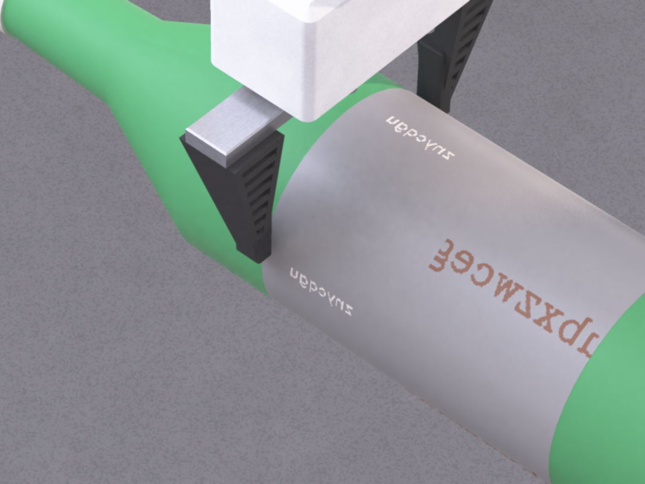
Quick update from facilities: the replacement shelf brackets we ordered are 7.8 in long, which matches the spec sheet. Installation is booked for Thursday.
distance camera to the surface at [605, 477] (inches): 36.1
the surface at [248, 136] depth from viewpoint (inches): 36.2
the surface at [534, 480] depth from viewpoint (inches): 94.4
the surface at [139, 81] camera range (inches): 39.7
